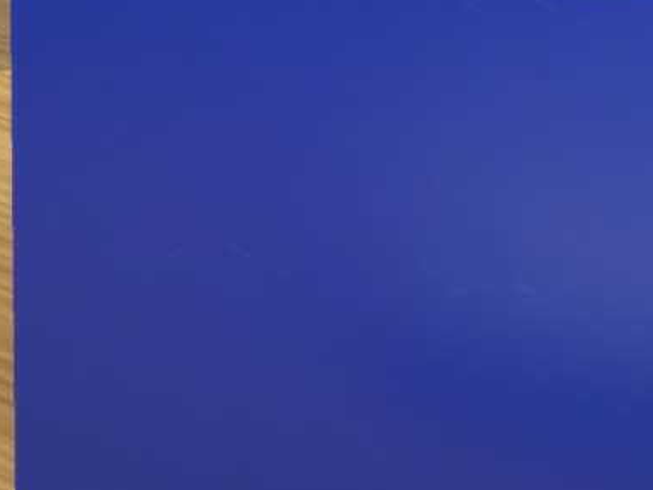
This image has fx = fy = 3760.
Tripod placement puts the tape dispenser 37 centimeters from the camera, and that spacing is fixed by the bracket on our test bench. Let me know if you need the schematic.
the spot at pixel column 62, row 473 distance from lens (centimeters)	70.5
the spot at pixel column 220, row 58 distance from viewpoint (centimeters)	66.7
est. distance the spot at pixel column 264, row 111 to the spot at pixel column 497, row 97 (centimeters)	4.3
